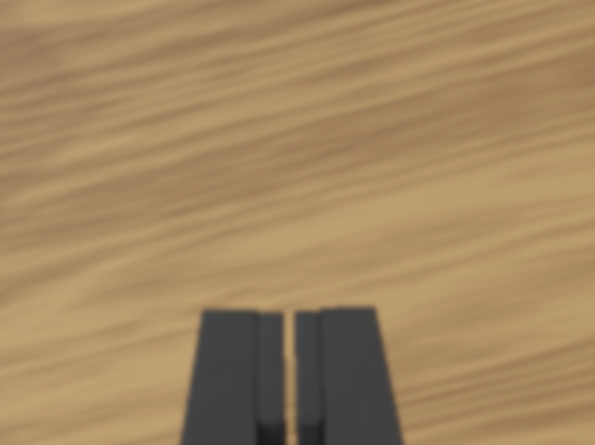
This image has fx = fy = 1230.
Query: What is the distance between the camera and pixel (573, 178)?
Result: 20.5 cm
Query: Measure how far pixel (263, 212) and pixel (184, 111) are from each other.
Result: 2.3 cm
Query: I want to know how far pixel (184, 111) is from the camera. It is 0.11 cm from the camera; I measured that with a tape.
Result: That 0.11 cm doesn't fit this picture. I'd estimate 21.7 cm.
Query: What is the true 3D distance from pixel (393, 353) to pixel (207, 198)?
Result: 4.2 cm
